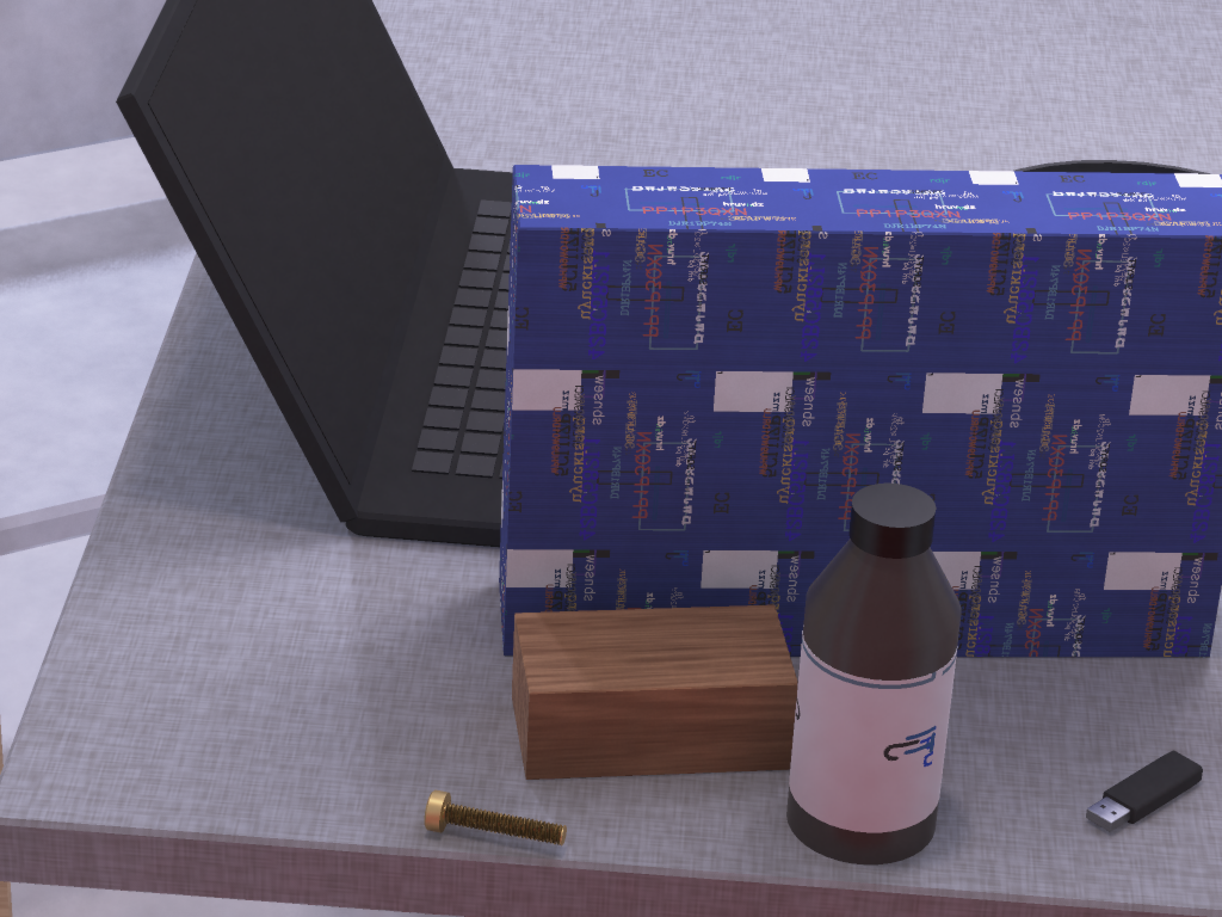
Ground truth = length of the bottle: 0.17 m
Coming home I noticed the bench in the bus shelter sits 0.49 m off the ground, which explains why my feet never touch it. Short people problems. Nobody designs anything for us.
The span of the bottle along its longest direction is 0.17 m.
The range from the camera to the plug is 1.466 m.
